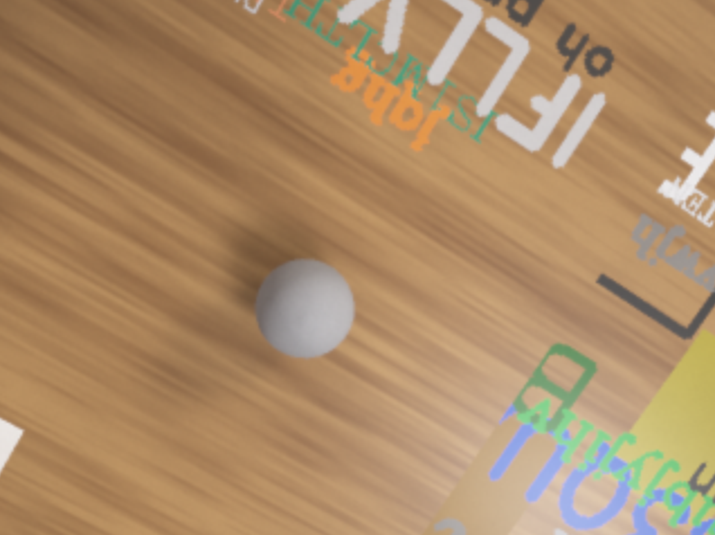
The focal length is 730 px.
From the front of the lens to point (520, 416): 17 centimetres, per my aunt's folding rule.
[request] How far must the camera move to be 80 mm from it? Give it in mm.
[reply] 90
